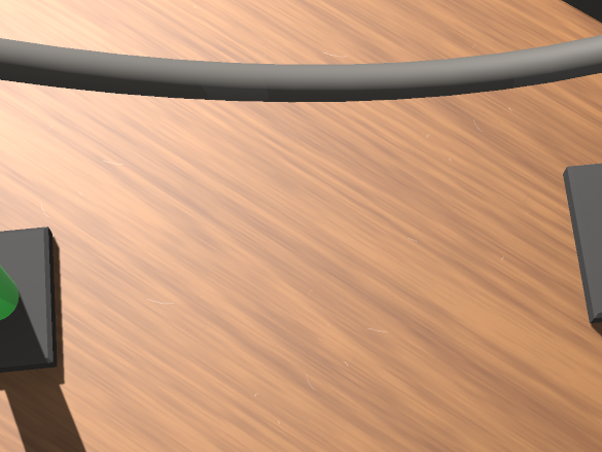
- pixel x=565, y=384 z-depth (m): 0.622
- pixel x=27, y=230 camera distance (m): 0.63
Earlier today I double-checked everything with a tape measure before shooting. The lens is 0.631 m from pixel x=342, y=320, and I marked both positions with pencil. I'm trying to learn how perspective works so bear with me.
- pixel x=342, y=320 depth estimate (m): 0.631
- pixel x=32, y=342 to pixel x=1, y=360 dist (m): 0.016
